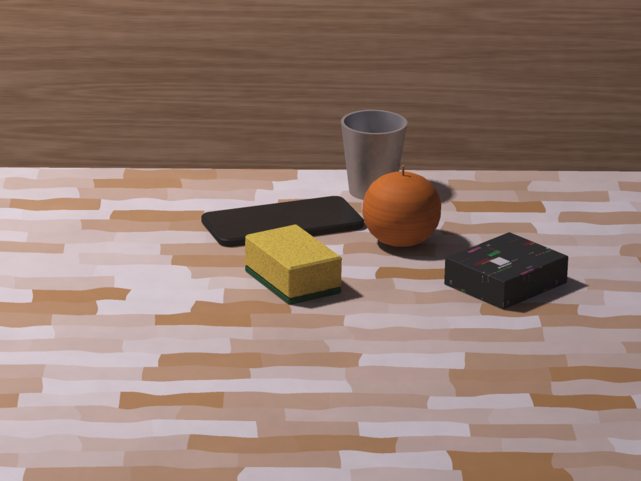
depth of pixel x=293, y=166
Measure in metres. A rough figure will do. 3.3 m
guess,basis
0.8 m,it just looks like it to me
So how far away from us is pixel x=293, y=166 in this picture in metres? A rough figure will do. 3.3 m
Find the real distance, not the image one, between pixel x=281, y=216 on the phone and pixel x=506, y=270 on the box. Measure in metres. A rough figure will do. 0.3 m
